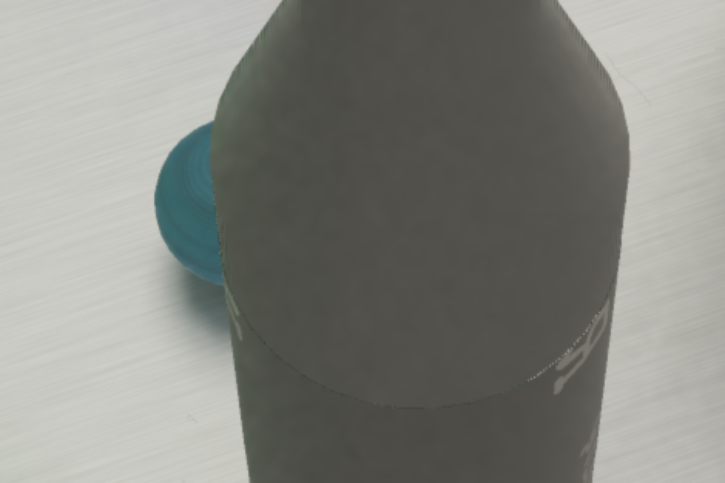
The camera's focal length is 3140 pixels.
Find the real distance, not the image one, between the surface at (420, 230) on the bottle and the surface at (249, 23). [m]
0.206 meters
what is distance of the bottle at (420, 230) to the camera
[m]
0.42 meters
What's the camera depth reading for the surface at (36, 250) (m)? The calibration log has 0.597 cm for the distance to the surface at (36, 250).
I think there's been a mix-up: it looks like 0.597 meters, not 0.597 cm.
